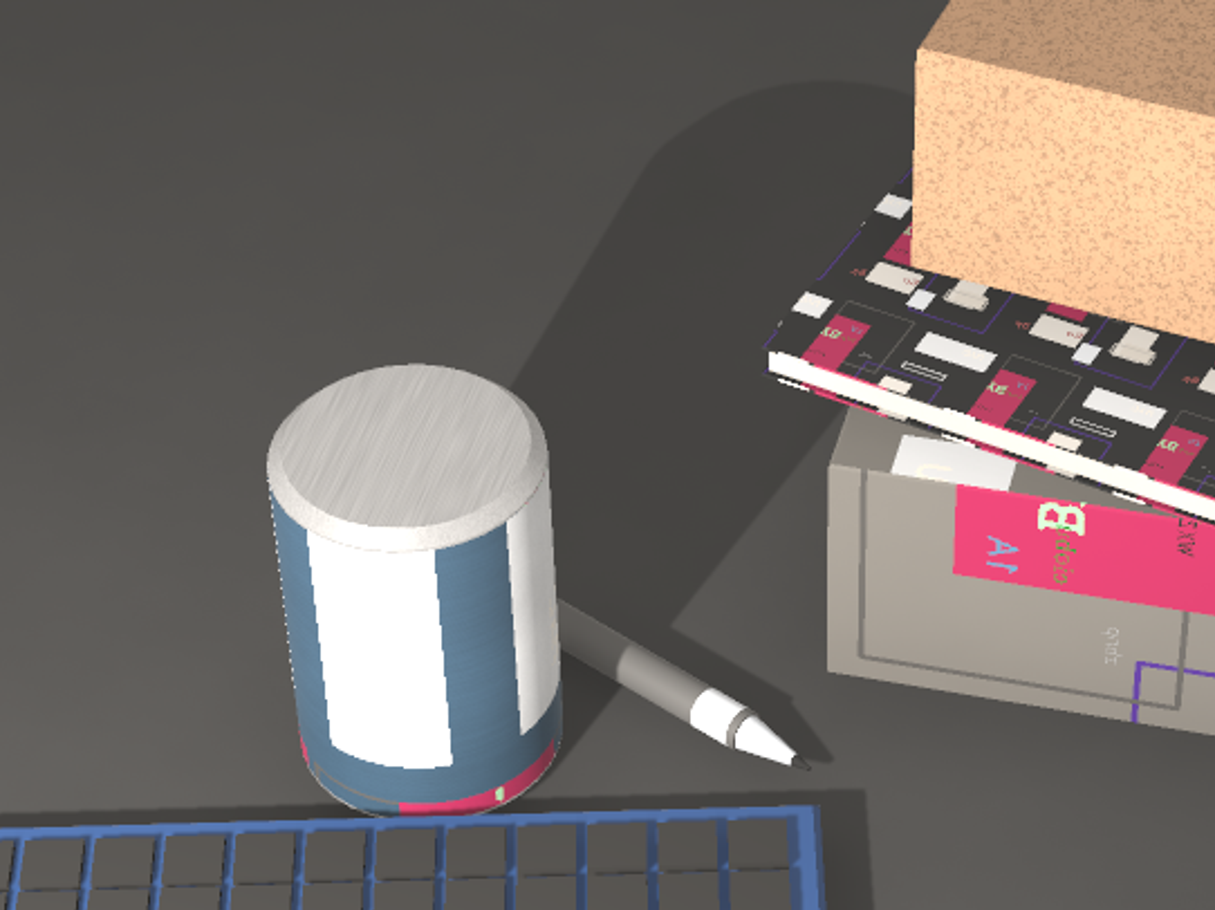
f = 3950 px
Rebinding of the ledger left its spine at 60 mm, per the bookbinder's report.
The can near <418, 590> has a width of 72 mm.
